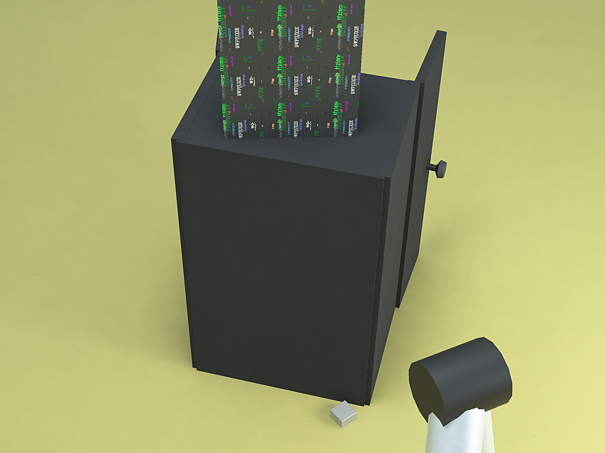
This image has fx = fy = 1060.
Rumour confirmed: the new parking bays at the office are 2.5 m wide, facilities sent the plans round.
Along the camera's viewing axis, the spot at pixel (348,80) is 1.22 m out.
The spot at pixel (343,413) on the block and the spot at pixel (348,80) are 0.52 m apart.
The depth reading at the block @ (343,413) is 1.51 m.
